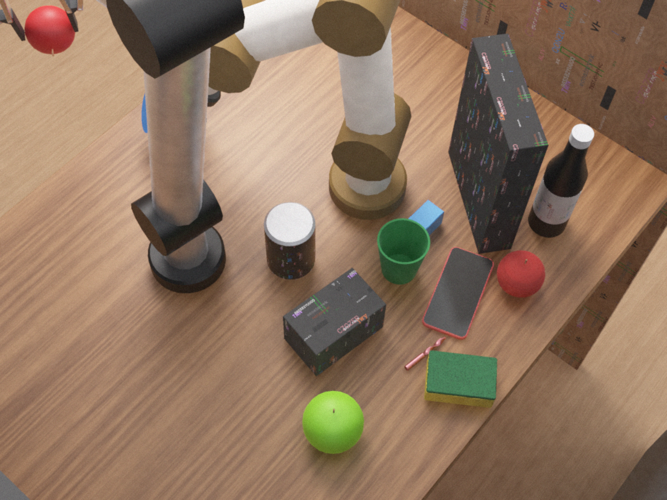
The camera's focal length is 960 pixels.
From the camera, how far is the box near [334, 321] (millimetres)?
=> 1330 mm.
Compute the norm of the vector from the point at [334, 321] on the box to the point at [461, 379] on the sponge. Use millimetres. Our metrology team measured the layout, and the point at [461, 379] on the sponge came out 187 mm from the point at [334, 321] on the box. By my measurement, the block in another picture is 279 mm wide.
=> 187 mm.
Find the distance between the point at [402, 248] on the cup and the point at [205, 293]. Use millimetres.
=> 293 mm.
